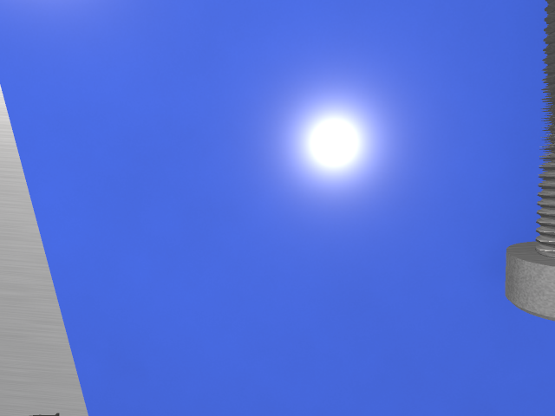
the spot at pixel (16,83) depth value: 16.7 centimetres
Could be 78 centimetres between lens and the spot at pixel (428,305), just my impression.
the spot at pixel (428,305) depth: 17.3 centimetres
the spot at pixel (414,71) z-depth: 15.9 centimetres
